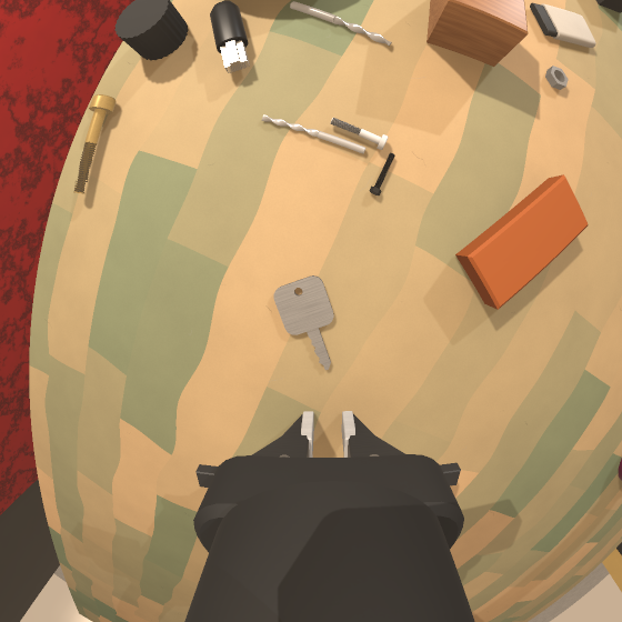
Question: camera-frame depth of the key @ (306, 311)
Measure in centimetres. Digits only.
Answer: 15.1

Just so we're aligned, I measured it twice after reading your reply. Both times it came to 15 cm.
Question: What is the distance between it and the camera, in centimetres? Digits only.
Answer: 15

